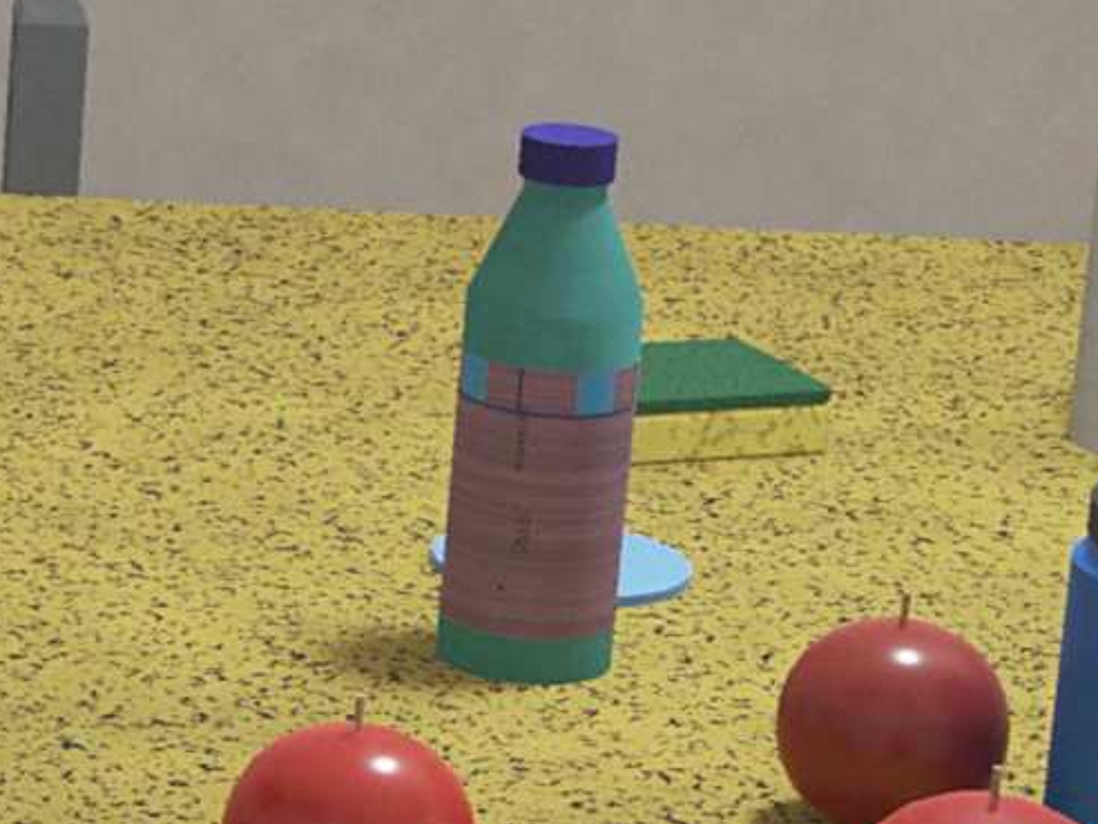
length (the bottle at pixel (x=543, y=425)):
0.17 m
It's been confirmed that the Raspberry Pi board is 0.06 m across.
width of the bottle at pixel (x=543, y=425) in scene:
0.05 m
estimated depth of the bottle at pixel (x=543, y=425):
1.93 m
